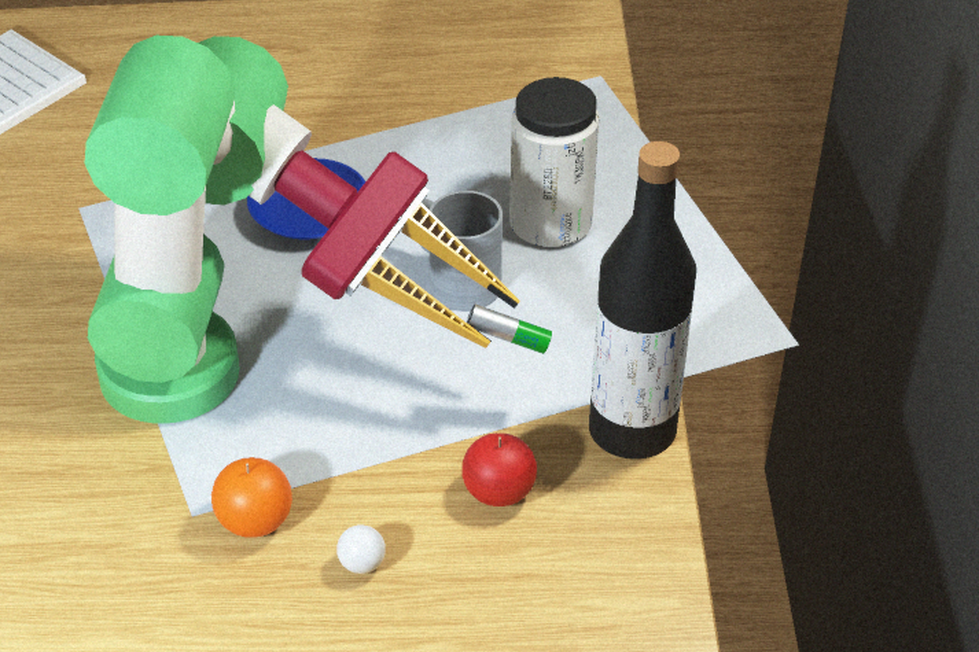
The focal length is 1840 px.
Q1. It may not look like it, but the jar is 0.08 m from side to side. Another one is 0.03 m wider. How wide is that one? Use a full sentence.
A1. It works out to 0.11 m.

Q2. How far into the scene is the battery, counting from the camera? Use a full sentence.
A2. The distance from the camera to the battery is 1.59 m.

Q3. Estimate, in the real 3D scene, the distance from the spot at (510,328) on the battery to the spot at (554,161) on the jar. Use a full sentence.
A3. A string stretched from the spot at (510,328) on the battery to the spot at (554,161) on the jar would measure 0.22 m.

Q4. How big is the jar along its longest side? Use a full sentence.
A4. The longest visible dimension of the jar is 0.16 m.

